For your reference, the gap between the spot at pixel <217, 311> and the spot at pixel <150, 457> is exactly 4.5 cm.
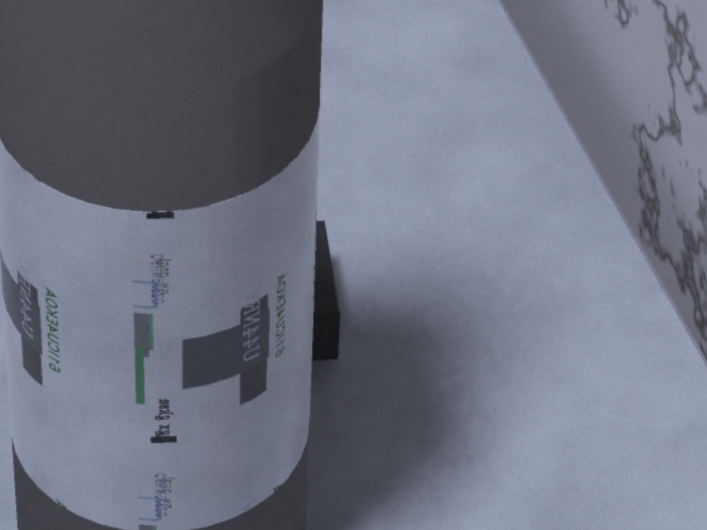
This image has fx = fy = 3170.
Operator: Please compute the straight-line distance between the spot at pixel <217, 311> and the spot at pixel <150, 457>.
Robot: 4.5 cm
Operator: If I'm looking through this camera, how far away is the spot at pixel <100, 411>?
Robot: around 67.4 cm
